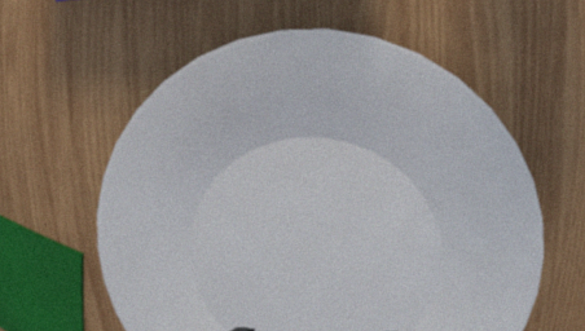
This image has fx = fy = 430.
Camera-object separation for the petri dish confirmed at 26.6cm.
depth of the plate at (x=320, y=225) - 21.8cm
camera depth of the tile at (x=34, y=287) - 26.1cm
